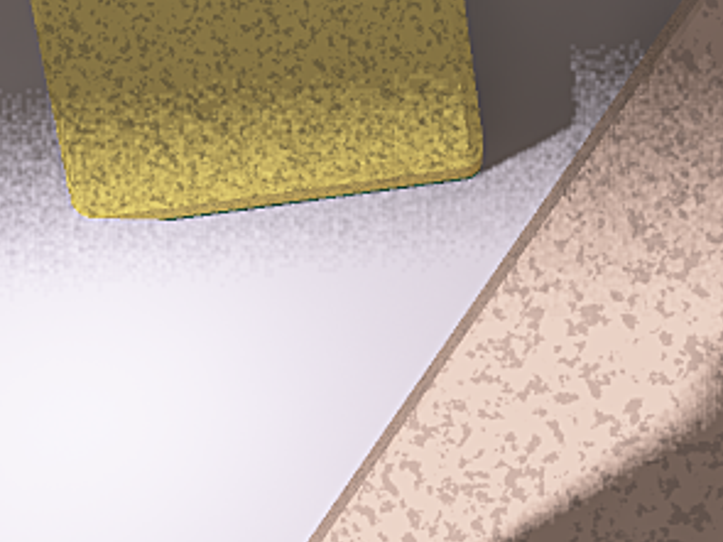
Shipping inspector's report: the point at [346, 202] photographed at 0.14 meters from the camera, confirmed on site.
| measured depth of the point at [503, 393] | 0.1 meters |
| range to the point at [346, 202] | 0.14 meters |
